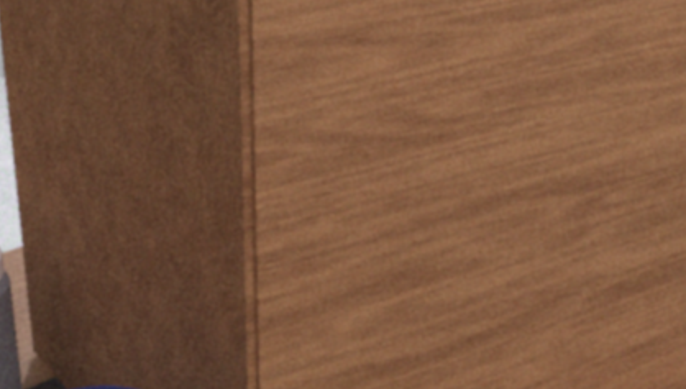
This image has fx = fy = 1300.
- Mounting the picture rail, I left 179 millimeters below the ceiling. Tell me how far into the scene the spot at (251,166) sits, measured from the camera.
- roughly 552 millimeters
